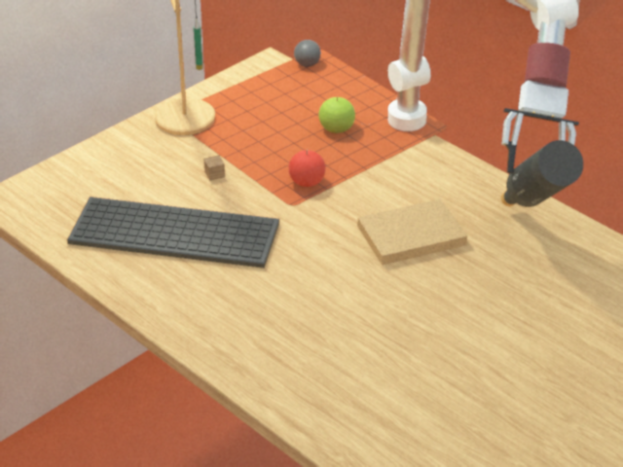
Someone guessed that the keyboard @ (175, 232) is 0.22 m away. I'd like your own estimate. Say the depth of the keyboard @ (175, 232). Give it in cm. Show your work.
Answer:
Actual size ~ 35.5 cm
Edge pixels: (78, 219), (273, 243)
Size in pixels = sqrt((273 - 78)**2 + (243 - 219)**2) = 196 px
Focal length ~ 1430 px
Depth = focal length * actual size / size in pixels = 1430 * 35.5 / 196 = 259.0 cm
